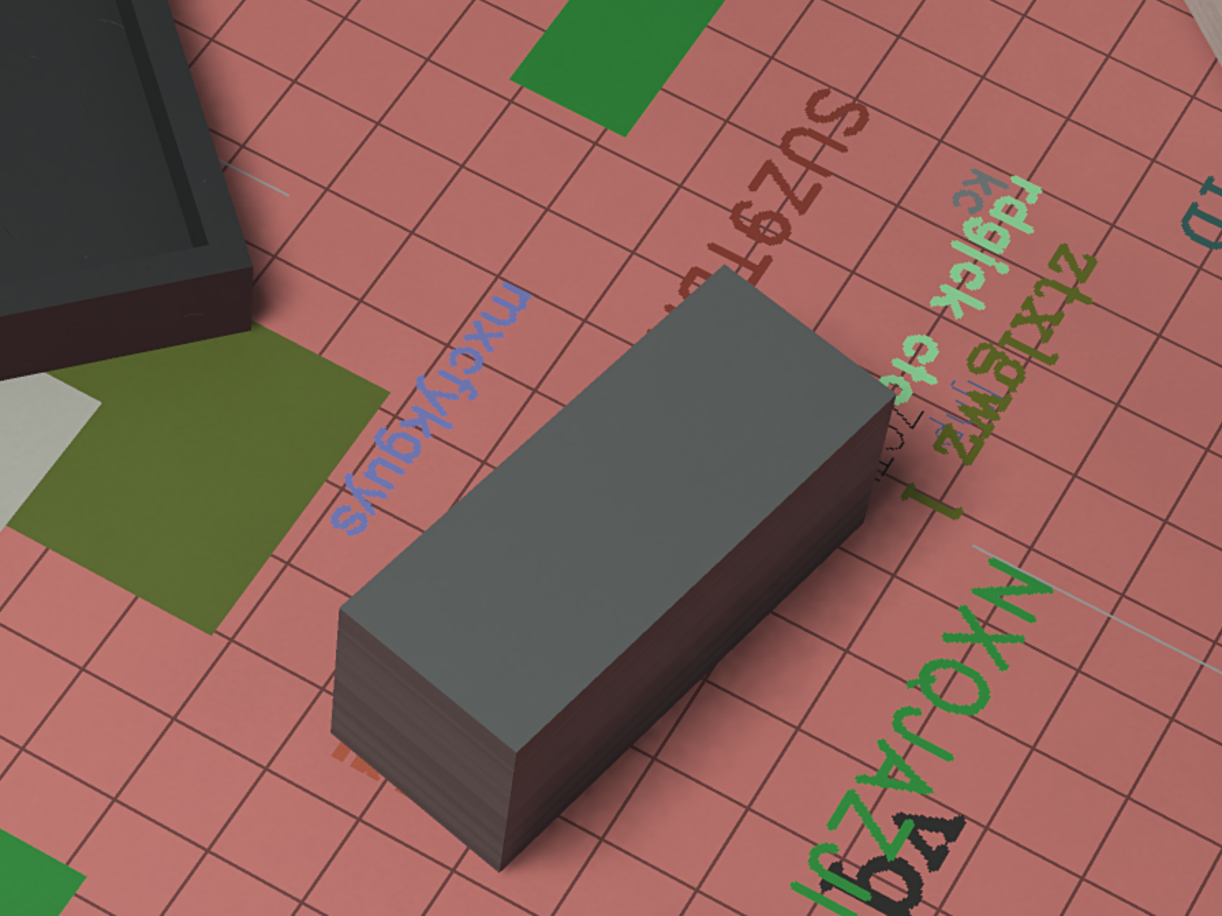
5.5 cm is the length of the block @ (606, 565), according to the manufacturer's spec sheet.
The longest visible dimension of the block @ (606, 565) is 5.5 cm.
